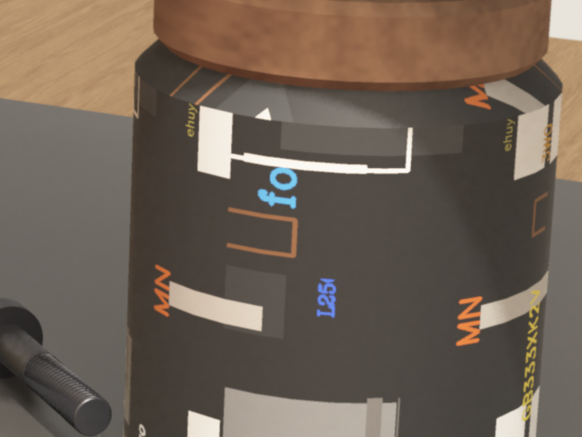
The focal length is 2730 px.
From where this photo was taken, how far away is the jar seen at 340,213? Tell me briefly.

The jar seen at 340,213 sits about 45.4 cm away.

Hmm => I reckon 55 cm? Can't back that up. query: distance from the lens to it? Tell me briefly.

It's 45.4 cm away.

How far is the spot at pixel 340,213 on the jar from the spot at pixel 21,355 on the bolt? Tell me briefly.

About 10.2 cm apart.

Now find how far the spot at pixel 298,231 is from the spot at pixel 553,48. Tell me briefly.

Around 478.3 cm, point to point.

